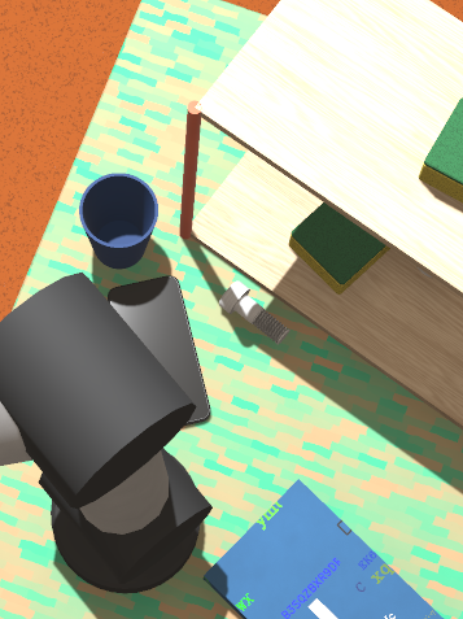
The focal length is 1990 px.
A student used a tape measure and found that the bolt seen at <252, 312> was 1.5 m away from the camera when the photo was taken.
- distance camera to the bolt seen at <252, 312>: 1.5 m
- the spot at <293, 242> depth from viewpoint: 1.5 m
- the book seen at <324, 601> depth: 1.4 m
